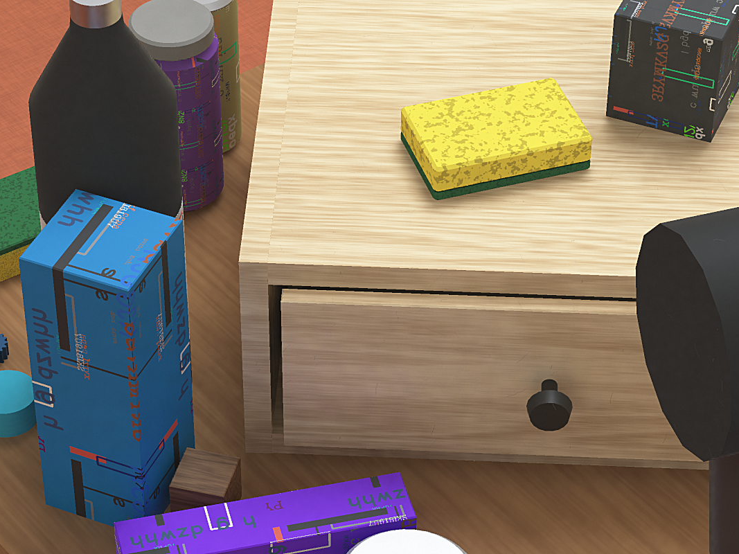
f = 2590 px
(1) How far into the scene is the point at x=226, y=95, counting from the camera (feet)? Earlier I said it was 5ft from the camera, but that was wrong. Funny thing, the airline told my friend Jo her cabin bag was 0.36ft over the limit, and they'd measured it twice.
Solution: 6ft.
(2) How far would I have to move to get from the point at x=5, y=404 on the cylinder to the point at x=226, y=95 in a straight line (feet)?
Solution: 1ft.
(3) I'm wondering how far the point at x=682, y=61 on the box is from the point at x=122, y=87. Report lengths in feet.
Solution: 1ft.
